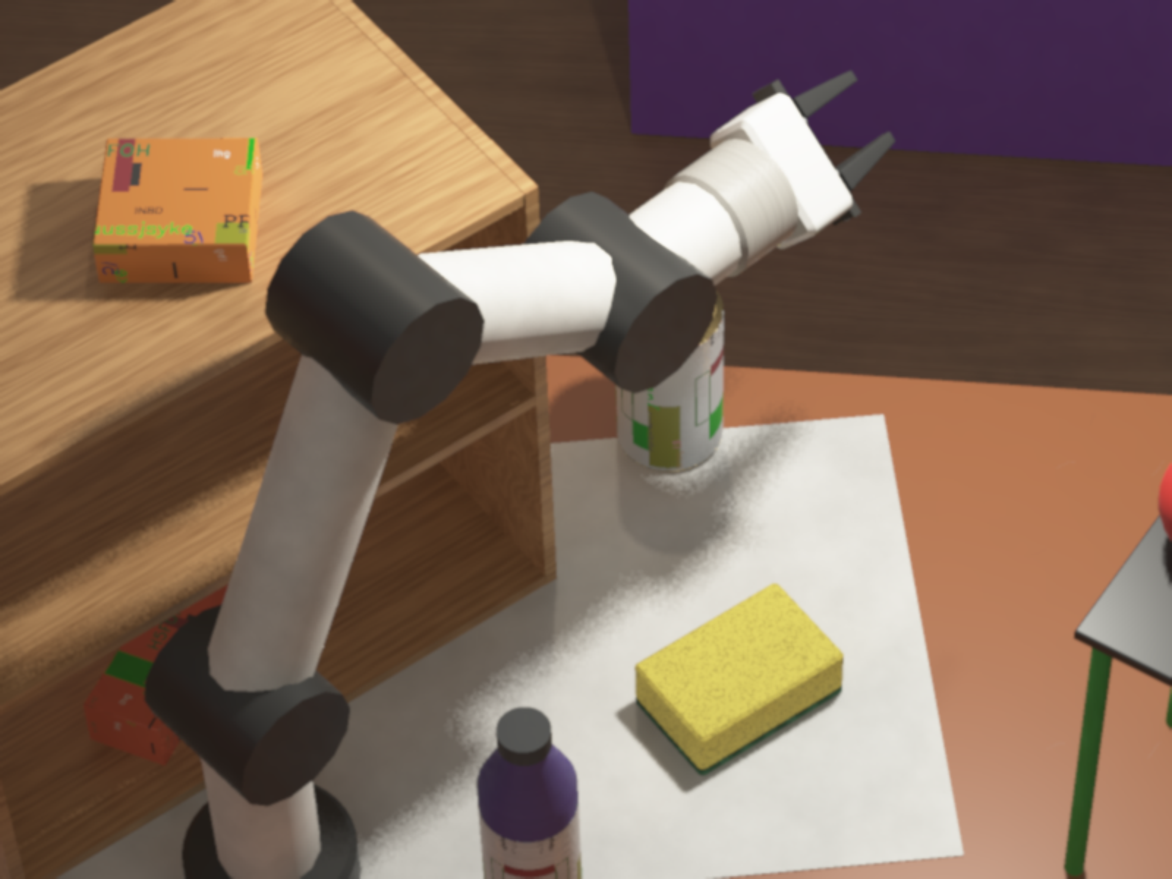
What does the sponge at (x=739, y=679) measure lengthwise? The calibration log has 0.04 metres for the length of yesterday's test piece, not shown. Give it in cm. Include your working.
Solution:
Depth ~ 230.8 cm
Opposite edges: (657, 727), (819, 629)
Span in the image = sqrt((819 - 657)**2 + (727 - 629)**2) = 189 px
Focal length ~ 3950 px
Physical span = depth * span in the image / focal length = 230.8 * 189 / 3950 = 11.0 cm
